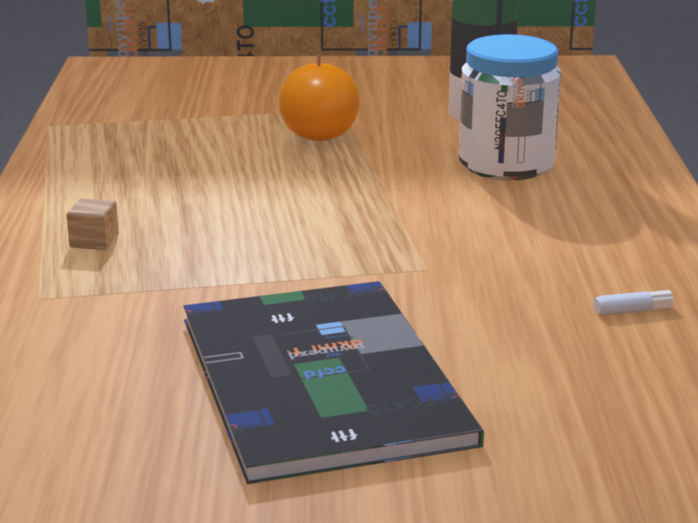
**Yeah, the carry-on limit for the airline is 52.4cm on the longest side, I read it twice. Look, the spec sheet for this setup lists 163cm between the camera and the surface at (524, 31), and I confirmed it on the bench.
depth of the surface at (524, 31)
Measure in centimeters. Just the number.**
163

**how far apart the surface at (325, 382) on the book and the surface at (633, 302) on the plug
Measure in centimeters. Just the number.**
22.7

